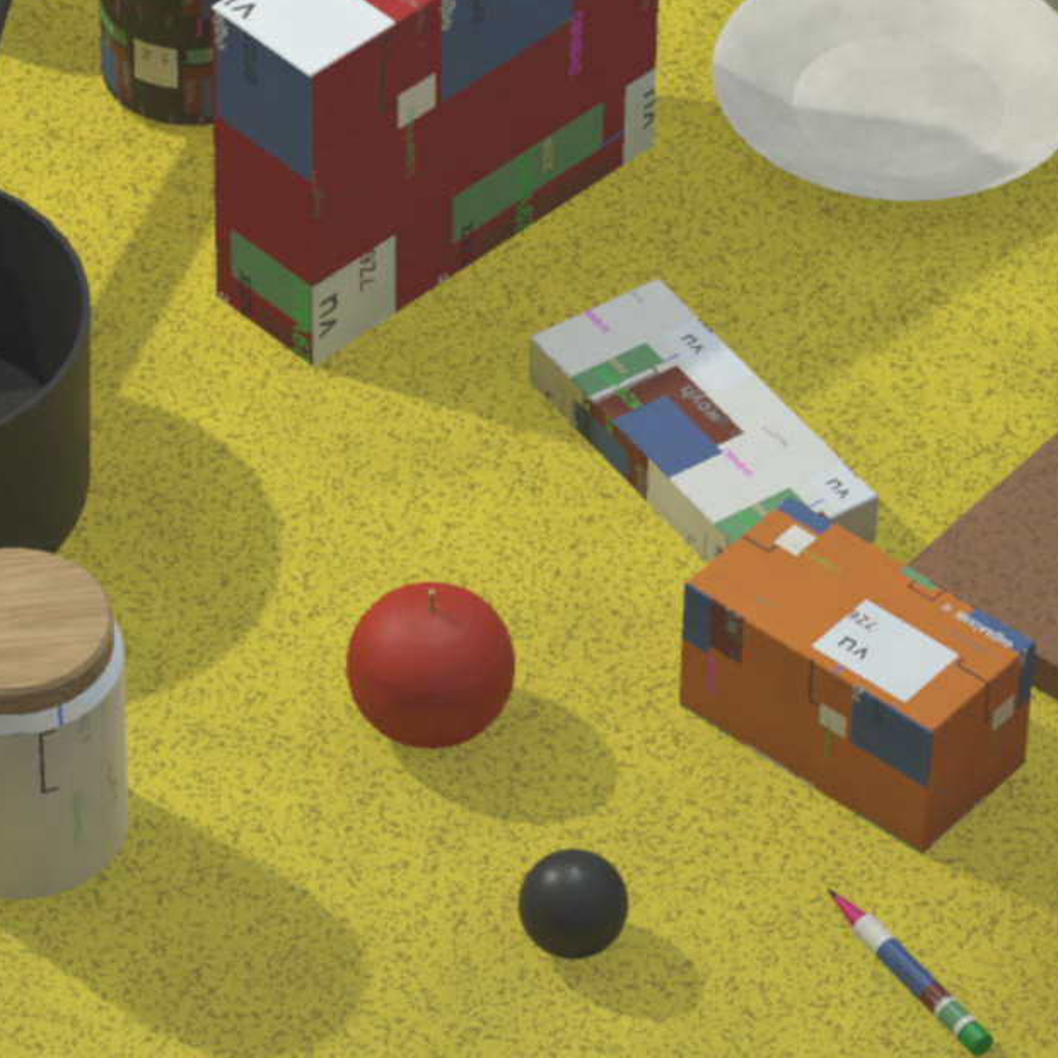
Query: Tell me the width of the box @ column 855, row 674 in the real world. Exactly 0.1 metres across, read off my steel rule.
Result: 0.1 metres
